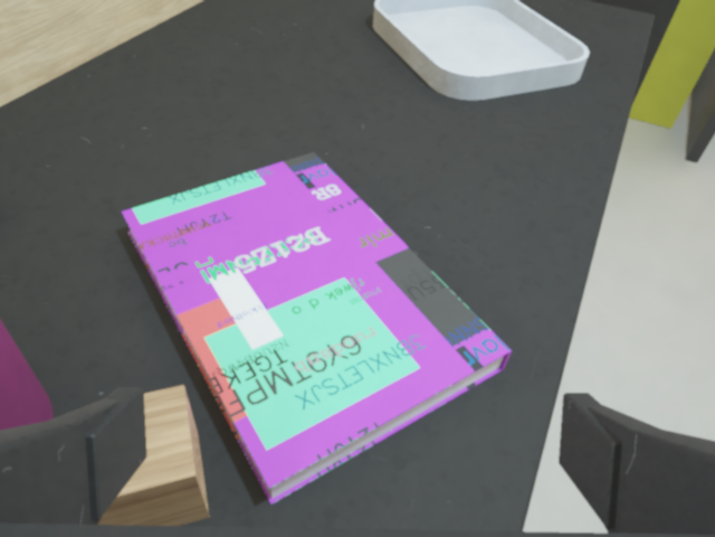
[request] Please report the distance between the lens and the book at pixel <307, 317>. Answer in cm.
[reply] 32 cm.
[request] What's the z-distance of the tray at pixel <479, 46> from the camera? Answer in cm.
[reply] 63 cm.
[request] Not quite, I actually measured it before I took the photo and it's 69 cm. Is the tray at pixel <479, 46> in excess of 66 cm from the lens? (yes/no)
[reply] Yes.
